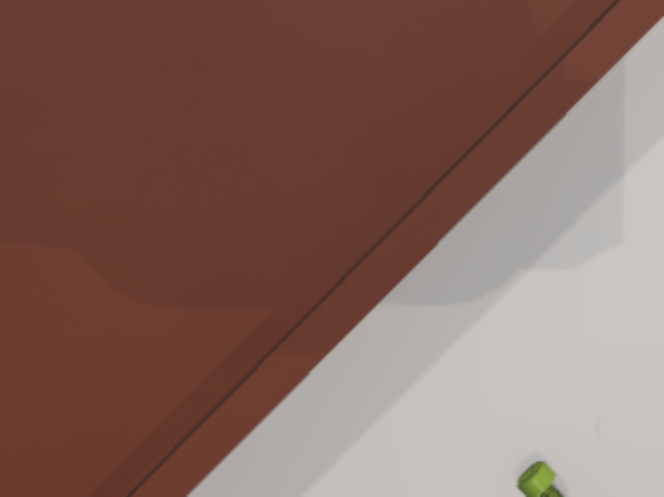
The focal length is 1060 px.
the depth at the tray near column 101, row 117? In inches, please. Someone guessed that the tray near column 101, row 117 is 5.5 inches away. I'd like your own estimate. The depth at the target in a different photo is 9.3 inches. Approximately 8.6 inches.
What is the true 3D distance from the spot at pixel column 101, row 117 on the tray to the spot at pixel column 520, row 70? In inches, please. approx 3.4 inches
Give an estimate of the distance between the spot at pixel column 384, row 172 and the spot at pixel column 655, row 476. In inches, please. roughly 3.3 inches
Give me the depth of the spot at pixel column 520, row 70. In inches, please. Maybe 8.3 inches.
